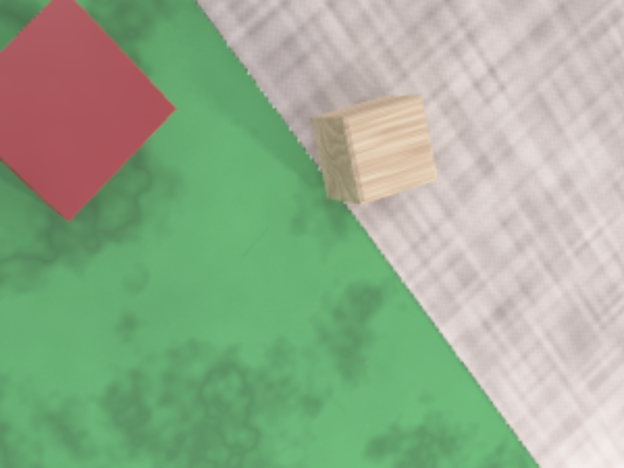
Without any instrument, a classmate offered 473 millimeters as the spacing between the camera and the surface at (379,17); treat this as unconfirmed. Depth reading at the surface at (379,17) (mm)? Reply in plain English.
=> About 352 millimeters from the camera.
